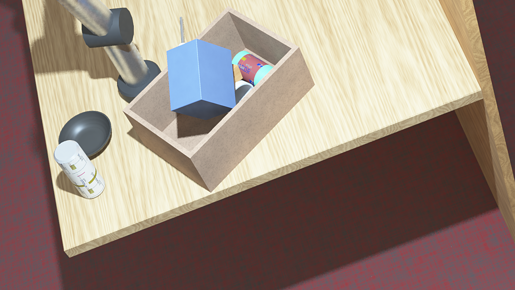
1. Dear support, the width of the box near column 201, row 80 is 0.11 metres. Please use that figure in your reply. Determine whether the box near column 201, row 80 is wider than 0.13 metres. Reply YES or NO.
NO.
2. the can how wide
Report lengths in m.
0.05 metres.
